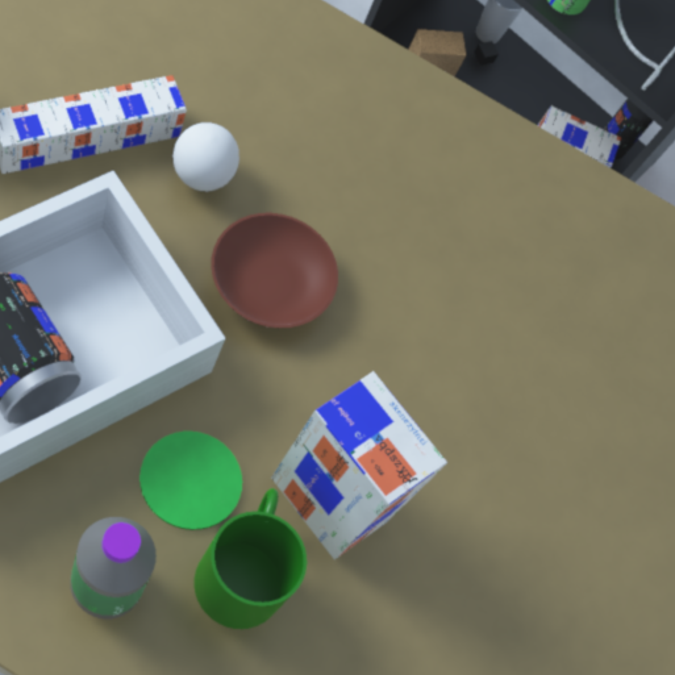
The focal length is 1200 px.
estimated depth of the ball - 118 centimeters
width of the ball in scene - 6 centimeters
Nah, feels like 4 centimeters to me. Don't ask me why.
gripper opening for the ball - 6 centimeters
